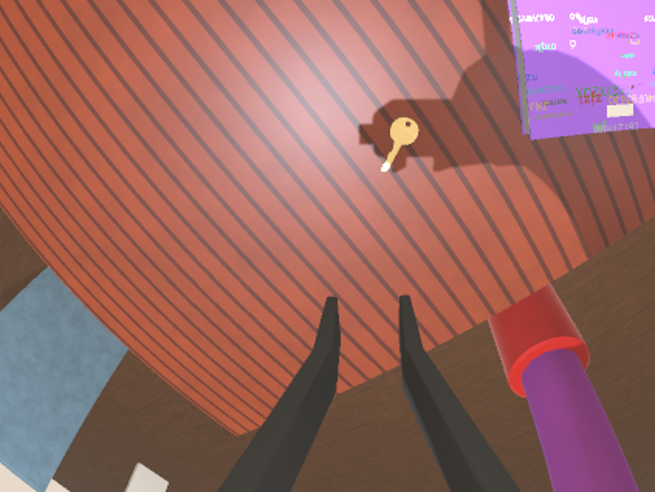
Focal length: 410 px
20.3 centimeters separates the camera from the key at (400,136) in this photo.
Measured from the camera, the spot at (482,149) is 20.2 centimeters away.
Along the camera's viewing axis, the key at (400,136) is 20.3 centimeters out.
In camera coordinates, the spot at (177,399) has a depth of 132.6 centimeters.
